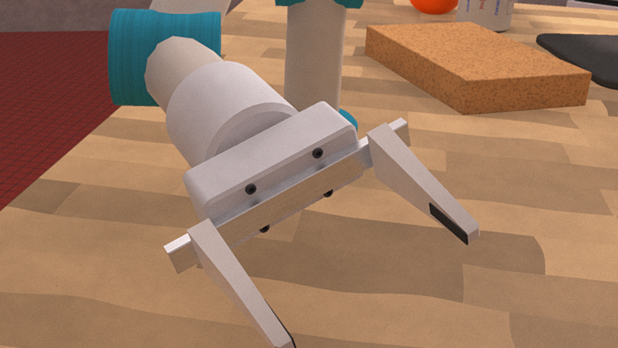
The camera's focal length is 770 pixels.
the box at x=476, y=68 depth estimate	75.8 cm
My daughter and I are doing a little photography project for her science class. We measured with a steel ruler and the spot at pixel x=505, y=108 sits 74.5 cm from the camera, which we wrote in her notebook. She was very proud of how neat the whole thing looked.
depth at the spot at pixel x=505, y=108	74.5 cm
